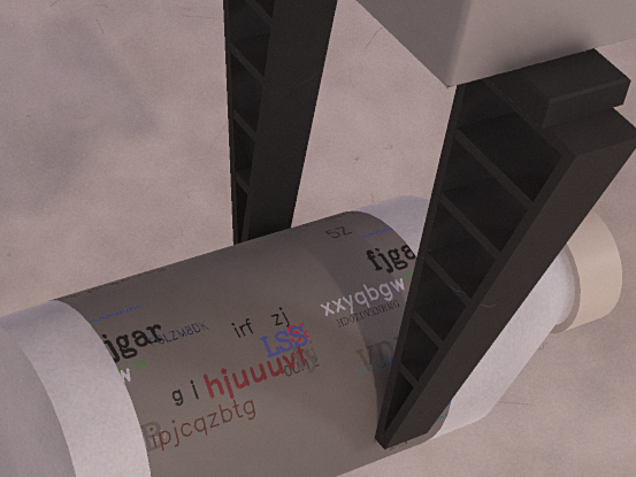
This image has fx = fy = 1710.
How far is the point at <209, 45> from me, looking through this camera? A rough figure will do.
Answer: 25 inches
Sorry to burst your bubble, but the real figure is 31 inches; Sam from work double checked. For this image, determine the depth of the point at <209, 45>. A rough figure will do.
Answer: 31 inches
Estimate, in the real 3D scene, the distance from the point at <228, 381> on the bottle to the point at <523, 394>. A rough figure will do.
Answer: 11 inches
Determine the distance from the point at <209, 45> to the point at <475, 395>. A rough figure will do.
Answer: 15 inches
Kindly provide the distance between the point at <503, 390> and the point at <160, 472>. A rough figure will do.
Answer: 4 inches
